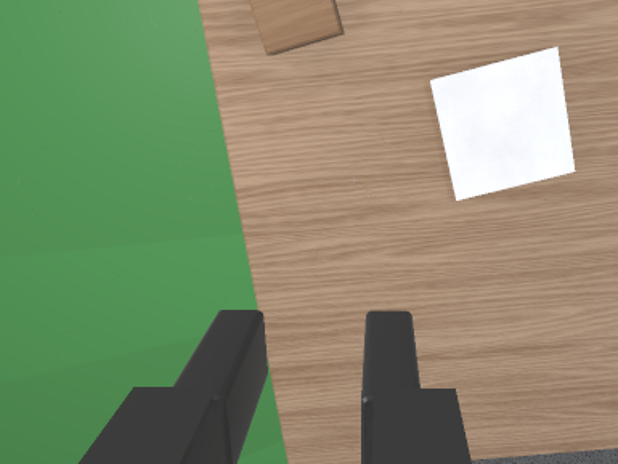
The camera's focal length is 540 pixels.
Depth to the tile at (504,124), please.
It's 381 mm away.
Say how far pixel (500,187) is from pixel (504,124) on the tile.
About 47 mm, straight-line.
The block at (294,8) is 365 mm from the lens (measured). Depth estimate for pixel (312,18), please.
365 mm from the camera.
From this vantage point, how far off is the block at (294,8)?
365 mm from the camera.
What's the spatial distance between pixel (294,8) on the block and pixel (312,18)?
It comes to 13 mm.
